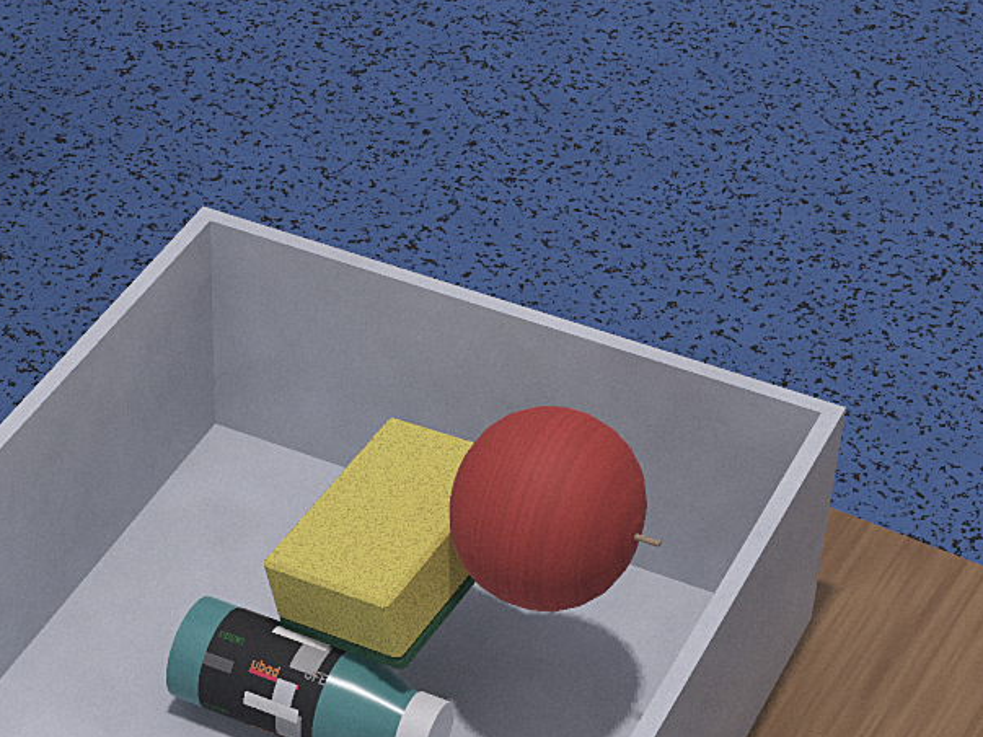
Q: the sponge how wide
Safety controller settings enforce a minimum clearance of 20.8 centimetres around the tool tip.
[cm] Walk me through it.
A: Depth ≈ 116.2 cm
Endpoints: (314, 638), (459, 464)
Size in pixels = √((459 - 314)² + (638 - 464)²) = 226 px
Focal length ≈ 2860 px
True size = depth · size in pixels / focal length = 116.2 · 226 / 2860 = 9.2 cm
